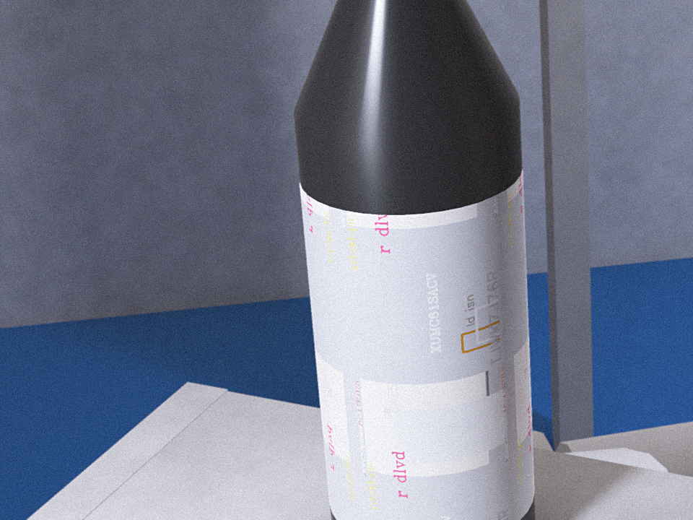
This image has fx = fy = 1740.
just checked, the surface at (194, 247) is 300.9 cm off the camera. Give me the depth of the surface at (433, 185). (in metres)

0.359 m

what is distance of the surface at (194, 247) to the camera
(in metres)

3.009 m

